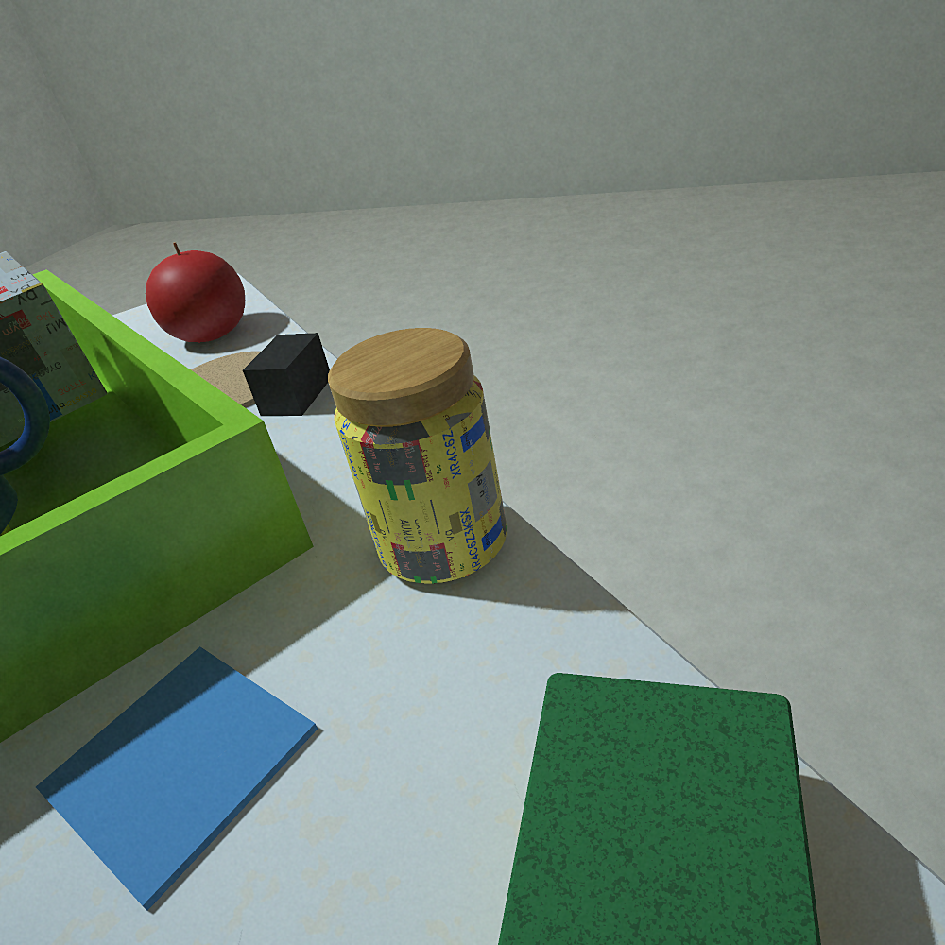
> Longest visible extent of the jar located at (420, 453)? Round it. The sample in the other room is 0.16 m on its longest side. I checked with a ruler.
0.11 m
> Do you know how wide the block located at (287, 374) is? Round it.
0.06 m
